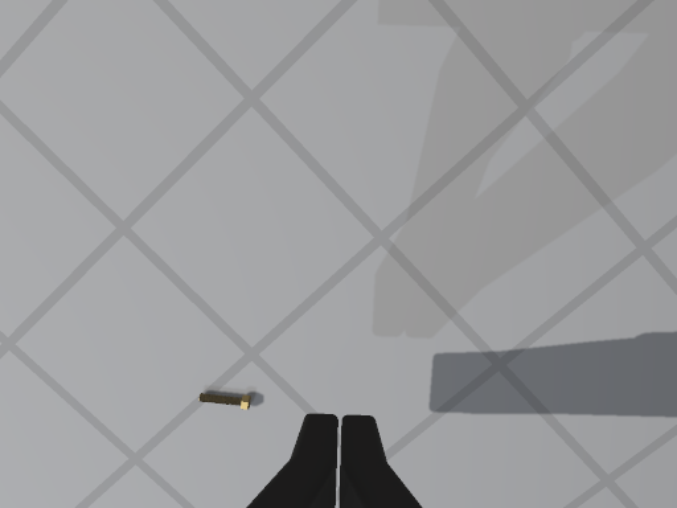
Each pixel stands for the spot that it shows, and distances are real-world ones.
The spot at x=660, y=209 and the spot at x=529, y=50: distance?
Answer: approx. 6.5 centimetres
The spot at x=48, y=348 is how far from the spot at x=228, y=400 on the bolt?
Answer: approx. 6.5 centimetres
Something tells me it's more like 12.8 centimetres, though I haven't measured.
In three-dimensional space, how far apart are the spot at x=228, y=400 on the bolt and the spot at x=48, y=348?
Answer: approx. 6.5 centimetres
